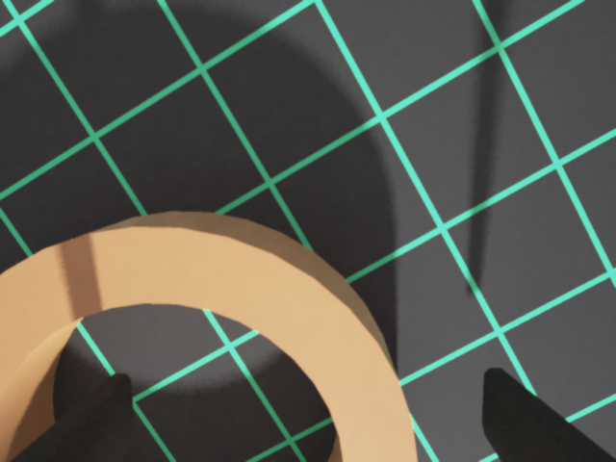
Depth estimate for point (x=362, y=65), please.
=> 0.108m
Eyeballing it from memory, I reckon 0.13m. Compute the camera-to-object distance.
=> 0.108m
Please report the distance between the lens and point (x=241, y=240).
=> 0.092m
